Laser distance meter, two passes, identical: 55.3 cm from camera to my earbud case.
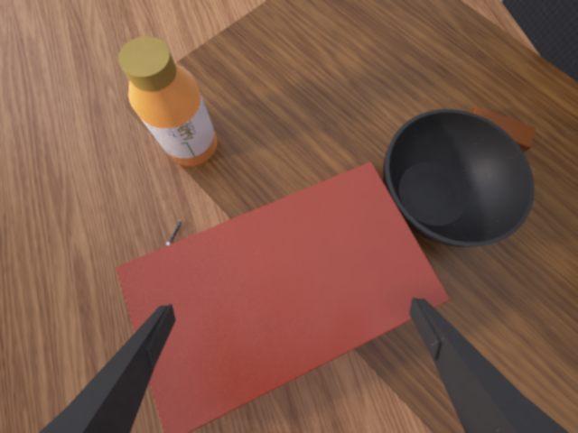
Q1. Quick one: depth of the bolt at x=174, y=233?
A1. 24.9 cm

